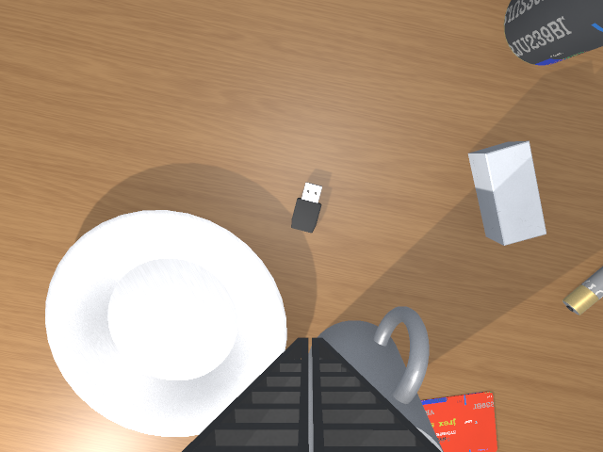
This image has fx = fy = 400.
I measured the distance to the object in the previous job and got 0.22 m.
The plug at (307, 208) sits 0.27 m from the camera.
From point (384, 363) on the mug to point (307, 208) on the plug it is 0.11 m.
